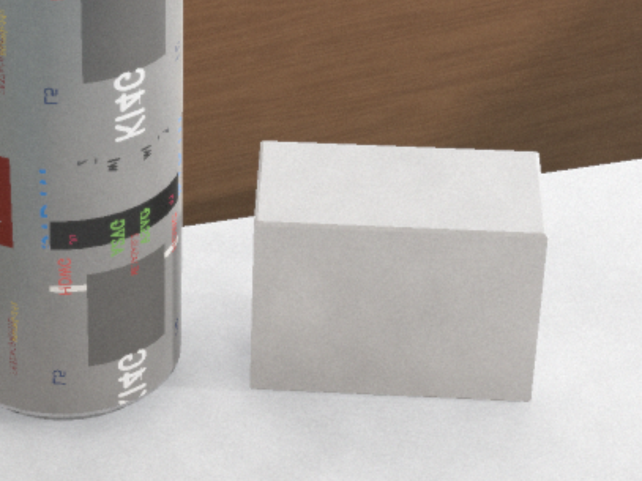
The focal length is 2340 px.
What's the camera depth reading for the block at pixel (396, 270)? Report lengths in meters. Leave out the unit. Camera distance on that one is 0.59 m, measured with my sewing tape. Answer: 0.59
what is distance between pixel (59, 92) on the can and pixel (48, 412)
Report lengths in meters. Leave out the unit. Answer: 0.094
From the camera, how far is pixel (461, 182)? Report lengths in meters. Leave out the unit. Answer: 0.602
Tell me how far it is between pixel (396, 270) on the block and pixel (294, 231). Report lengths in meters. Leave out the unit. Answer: 0.028
